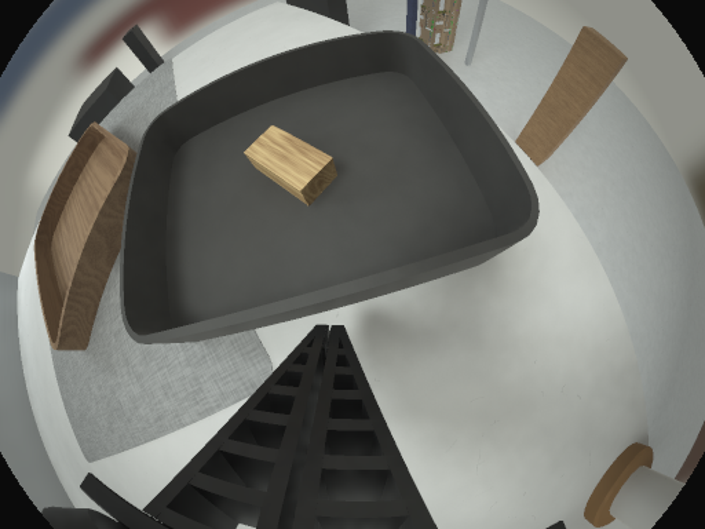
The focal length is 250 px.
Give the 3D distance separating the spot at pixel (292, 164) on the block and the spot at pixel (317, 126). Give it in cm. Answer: 5
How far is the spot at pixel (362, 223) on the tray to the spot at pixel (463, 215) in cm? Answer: 6
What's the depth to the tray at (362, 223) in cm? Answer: 14
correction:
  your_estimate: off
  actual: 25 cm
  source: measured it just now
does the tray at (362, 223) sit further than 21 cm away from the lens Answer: yep
